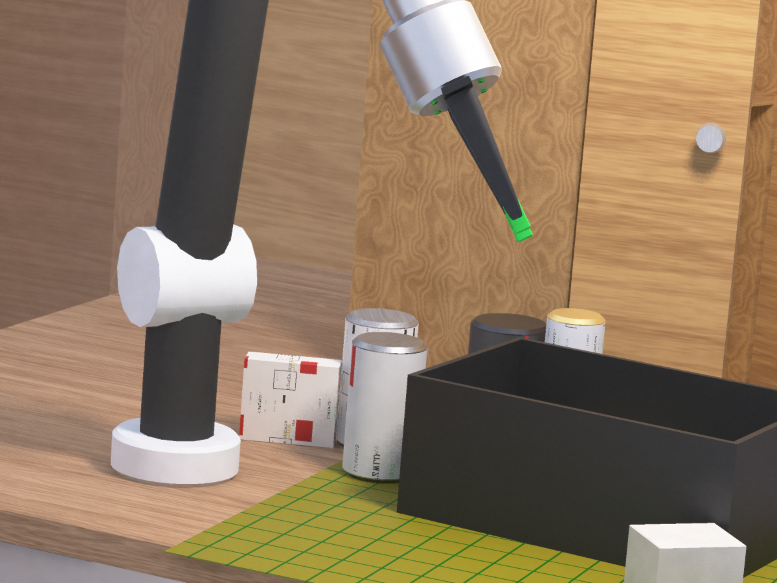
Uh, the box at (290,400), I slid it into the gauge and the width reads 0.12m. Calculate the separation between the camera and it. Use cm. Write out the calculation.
Real span = 12.0 cm (as stated)
Opposite edges: (242, 395), (338, 404)
Span in pixels = √((338 - 242)² + (404 - 395)²) = 96 px
Focal length ≈ 3030 px
Distance from the camera = focal length · real span / span in pixels = 3030 · 12.0 / 96 = 378.8 cm
